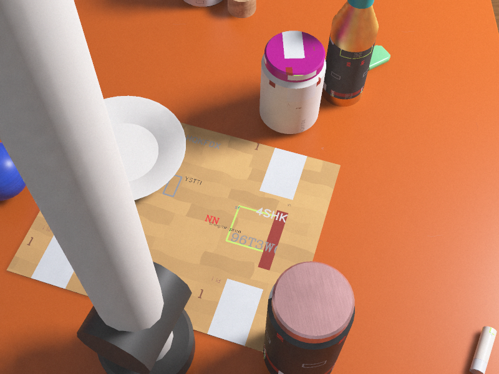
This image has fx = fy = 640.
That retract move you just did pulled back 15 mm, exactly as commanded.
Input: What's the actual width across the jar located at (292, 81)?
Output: around 72 mm
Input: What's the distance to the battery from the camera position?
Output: around 652 mm
